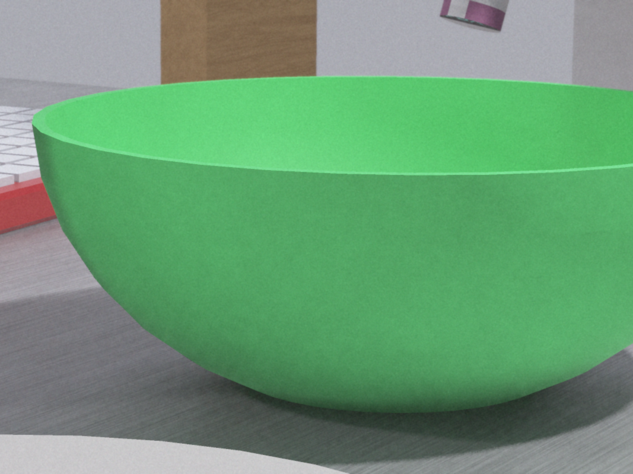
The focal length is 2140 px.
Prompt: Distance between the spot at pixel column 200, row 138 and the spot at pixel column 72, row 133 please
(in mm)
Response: 55

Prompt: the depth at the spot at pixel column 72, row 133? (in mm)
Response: 557

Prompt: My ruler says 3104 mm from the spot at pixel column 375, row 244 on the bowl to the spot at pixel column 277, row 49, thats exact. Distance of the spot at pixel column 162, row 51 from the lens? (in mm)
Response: 3410

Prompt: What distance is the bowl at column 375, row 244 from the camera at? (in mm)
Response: 453

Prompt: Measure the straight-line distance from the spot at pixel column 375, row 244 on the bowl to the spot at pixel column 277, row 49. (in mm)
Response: 3104

